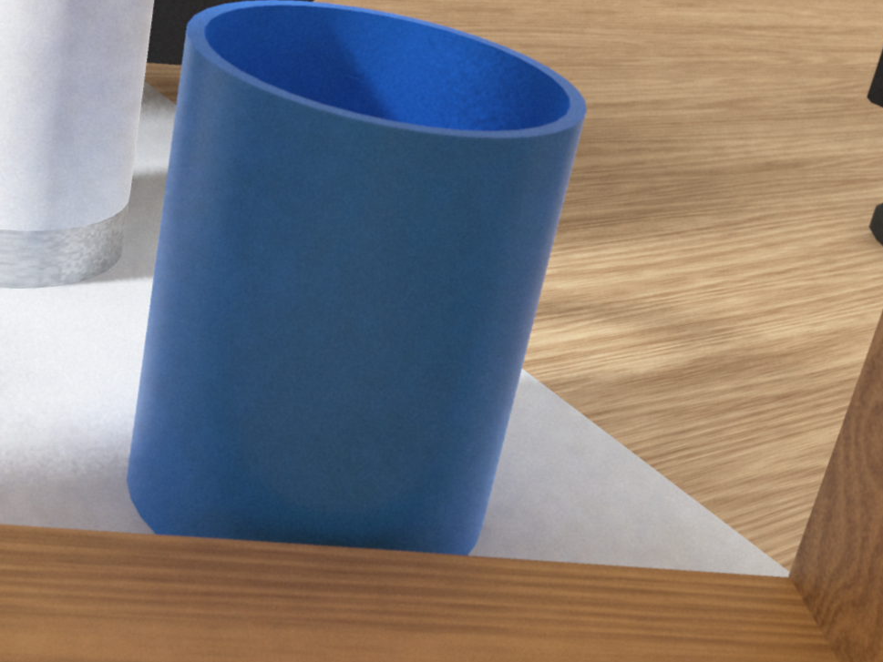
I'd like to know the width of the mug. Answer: 0.068 meters
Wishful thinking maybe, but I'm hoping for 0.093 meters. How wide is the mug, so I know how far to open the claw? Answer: 0.068 meters
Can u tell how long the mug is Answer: 0.106 meters
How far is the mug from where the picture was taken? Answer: 0.244 meters
